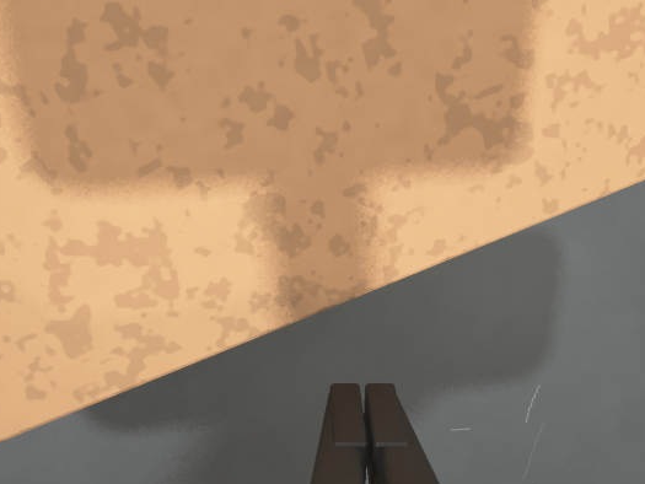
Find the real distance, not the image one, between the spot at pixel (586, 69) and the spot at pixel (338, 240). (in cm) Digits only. 4
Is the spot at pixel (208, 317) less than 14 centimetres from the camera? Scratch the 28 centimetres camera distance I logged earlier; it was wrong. yes
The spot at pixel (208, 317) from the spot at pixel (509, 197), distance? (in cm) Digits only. 5
